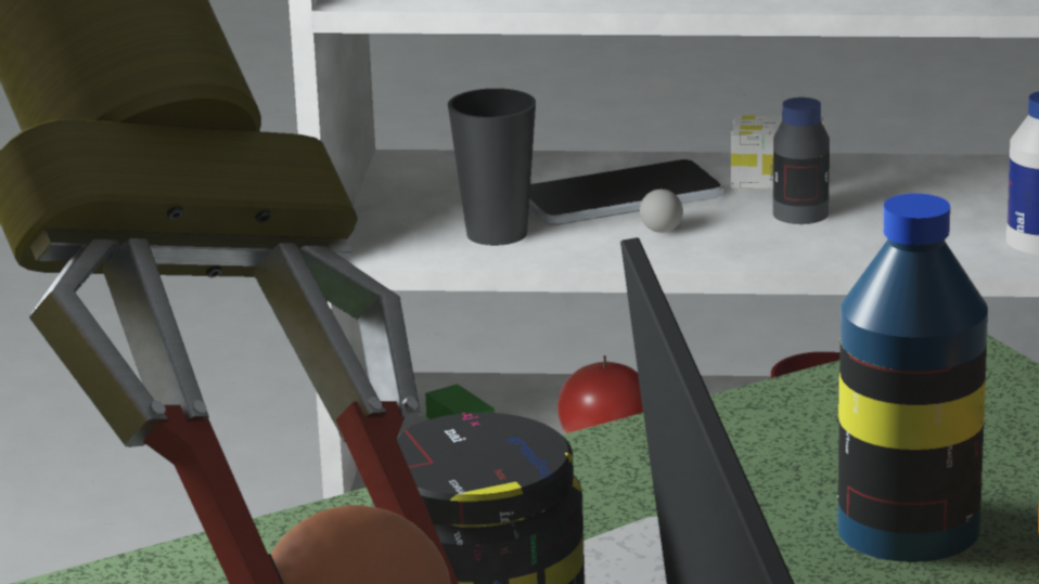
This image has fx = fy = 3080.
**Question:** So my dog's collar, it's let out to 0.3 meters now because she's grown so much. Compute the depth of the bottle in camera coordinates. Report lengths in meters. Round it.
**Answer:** 1.4 meters

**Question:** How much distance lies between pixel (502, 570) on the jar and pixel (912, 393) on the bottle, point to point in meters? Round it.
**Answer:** 0.2 meters

